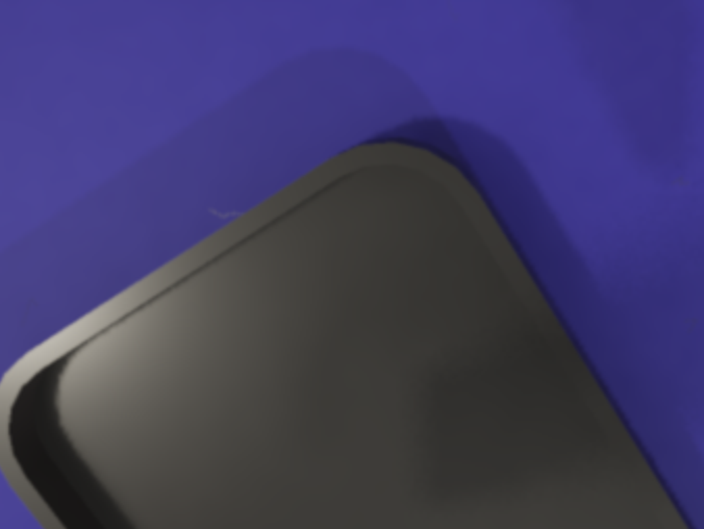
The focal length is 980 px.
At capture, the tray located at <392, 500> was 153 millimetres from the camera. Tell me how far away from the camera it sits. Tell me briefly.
It's 153 millimetres away.
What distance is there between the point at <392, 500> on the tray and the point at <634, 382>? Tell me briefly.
It comes to 42 millimetres.
